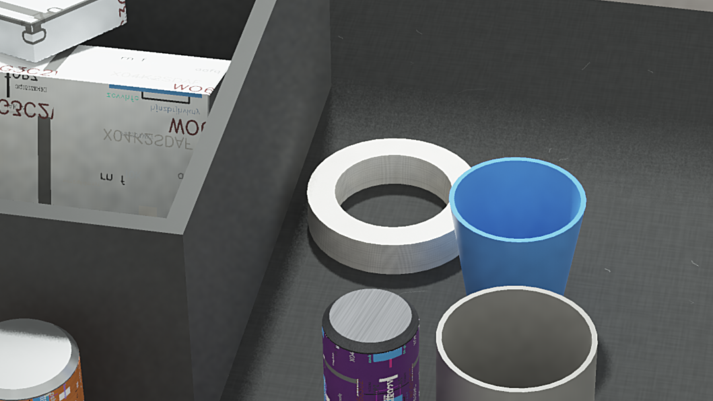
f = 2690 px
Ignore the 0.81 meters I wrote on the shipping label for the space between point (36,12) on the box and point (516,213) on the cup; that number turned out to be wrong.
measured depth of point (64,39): 1.72 meters
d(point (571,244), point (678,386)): 0.11 meters
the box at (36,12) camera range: 1.71 meters
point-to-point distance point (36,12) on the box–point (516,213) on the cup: 0.33 meters
